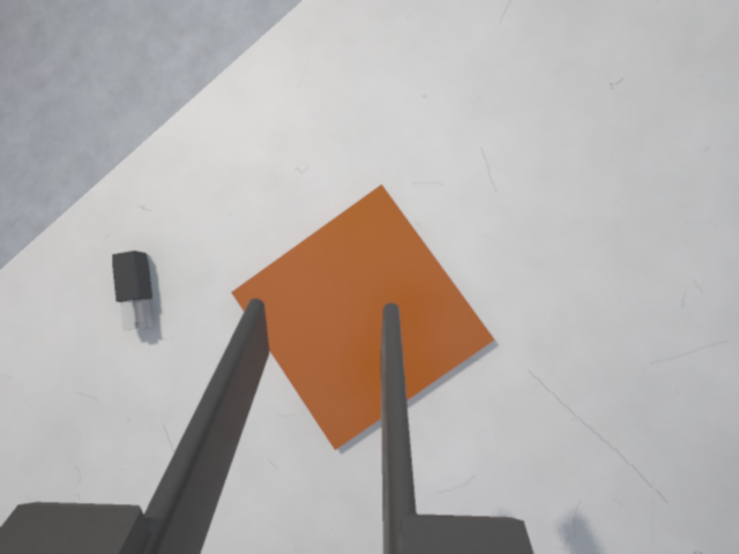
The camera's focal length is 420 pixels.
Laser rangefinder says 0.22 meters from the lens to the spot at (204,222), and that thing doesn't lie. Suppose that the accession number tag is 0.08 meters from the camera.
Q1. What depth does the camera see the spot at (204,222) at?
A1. 0.22 meters

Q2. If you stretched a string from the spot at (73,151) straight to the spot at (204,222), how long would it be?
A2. about 1.242 meters

